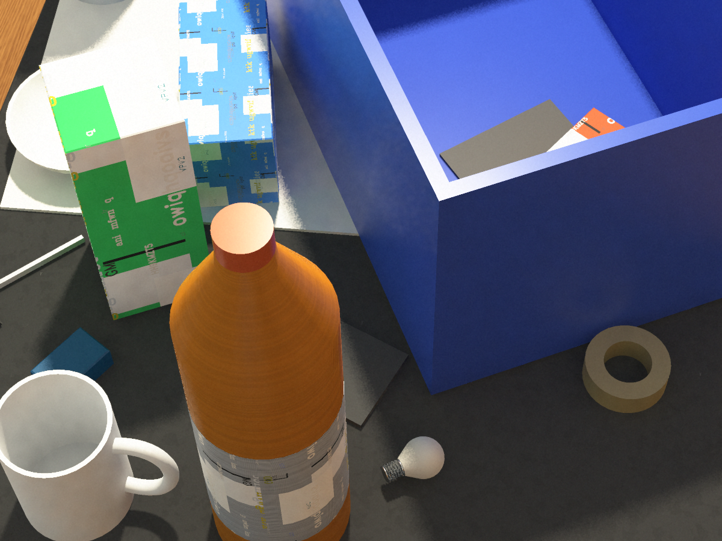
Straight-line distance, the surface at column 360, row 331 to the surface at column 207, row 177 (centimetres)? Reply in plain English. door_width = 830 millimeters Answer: Roughly 15.6 cm.
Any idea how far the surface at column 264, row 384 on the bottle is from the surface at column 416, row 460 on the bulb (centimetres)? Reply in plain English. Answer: That's roughly 23.4 cm.
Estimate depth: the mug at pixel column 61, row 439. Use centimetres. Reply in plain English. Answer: Its depth is about 100 cm.
